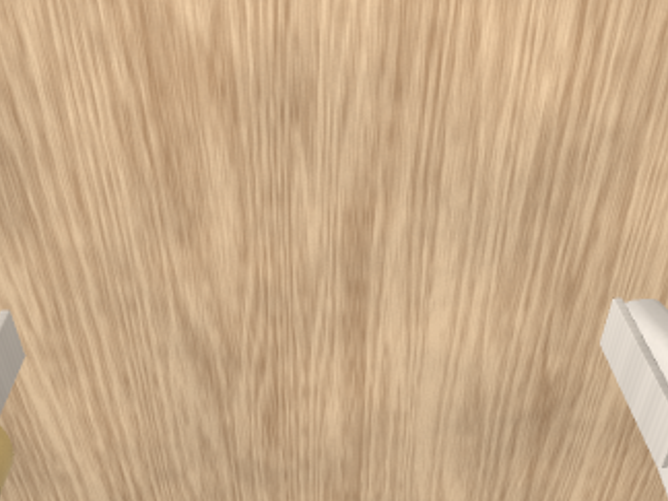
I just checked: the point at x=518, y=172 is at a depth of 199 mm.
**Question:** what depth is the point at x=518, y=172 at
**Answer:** 199 mm

